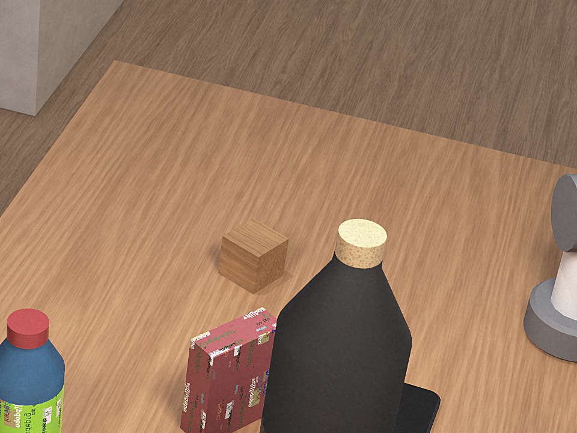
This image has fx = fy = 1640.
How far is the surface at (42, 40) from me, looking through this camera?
3144 millimetres
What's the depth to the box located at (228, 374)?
1254 millimetres
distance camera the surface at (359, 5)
3790 millimetres
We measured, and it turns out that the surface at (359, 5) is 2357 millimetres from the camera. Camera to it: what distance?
2357 millimetres
